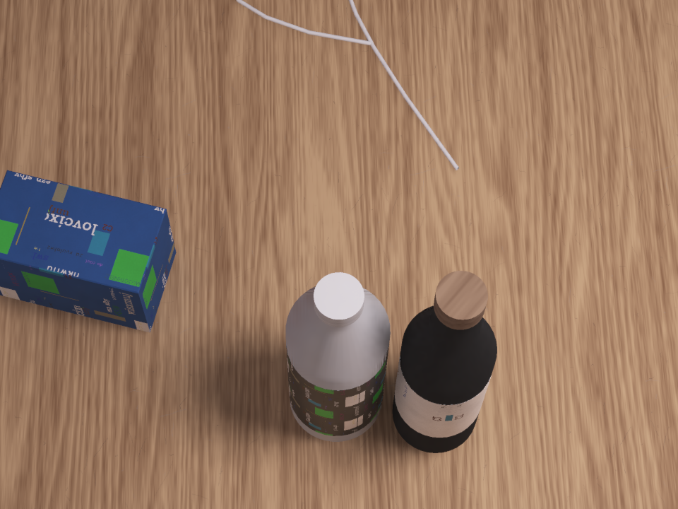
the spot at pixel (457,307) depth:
888 mm
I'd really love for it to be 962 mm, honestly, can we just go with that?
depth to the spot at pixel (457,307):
888 mm
